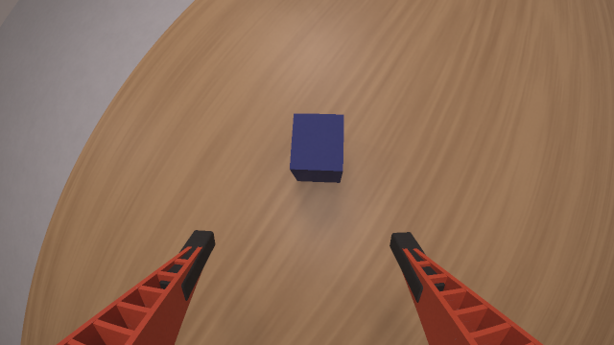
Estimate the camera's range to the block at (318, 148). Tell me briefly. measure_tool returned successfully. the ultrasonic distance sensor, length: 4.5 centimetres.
I'd say 12.3 centimetres.

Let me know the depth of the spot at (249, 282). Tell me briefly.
Its depth is about 14.3 centimetres.

